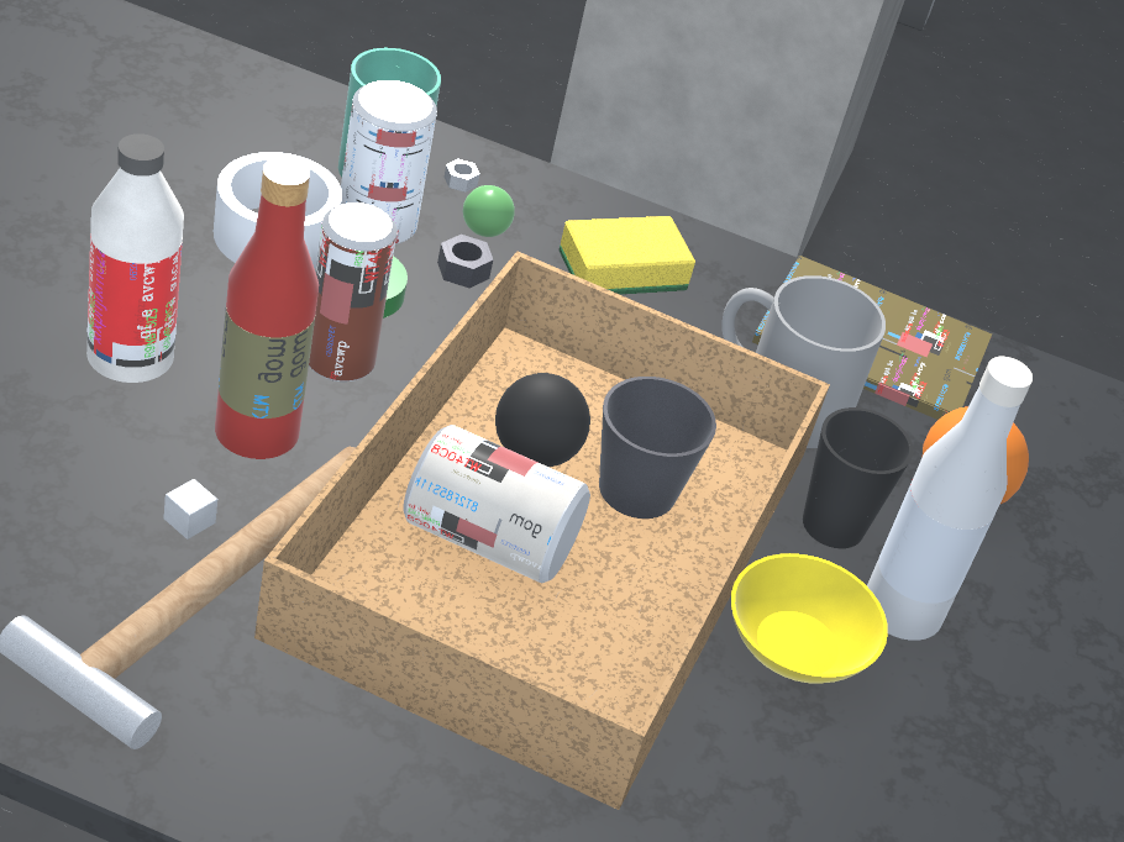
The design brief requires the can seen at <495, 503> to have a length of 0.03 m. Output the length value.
about 0.12 m

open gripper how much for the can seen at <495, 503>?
about 0.07 m

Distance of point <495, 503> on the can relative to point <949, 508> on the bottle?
about 0.3 m

